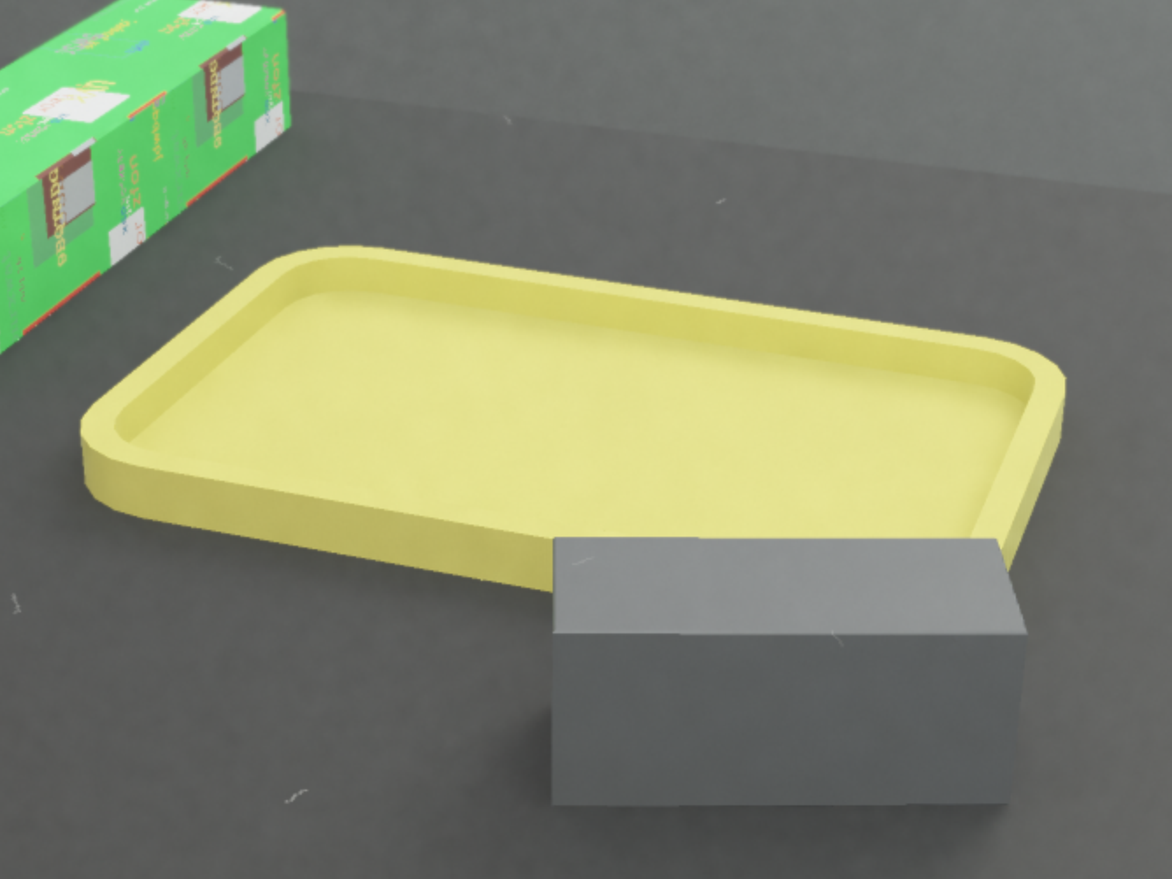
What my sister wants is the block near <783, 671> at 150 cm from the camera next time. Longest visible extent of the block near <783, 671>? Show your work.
Distance from the camera: about 40.0 cm
Opposite edges: (553, 671), (1023, 671)
Apparent size = 1023 - 553 = 470 px
Focal length: about 2480 px
Actual size = distance from the camera * apparent size / focal length = 40.0 * 470 / 2480 = 7.6 cm
